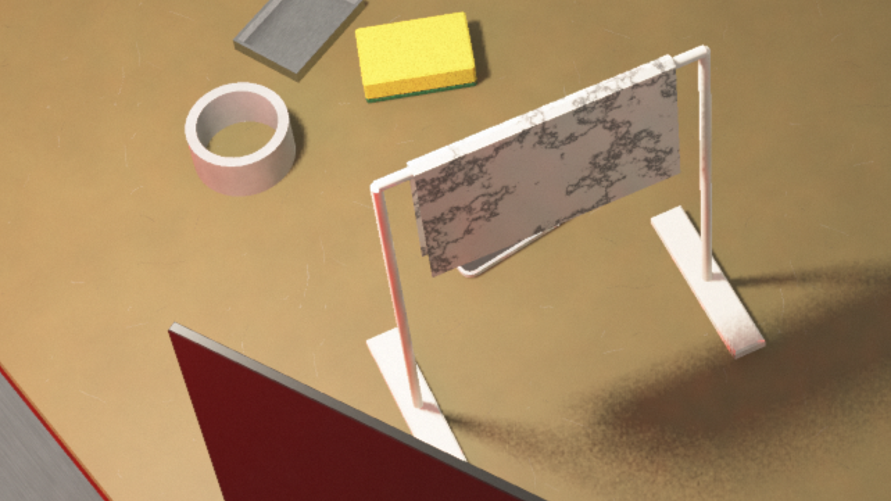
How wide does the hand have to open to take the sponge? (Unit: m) 0.07 m
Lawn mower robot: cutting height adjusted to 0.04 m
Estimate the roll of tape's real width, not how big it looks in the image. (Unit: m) 0.09 m
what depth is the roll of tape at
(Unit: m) 2.36 m
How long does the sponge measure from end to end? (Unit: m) 0.1 m
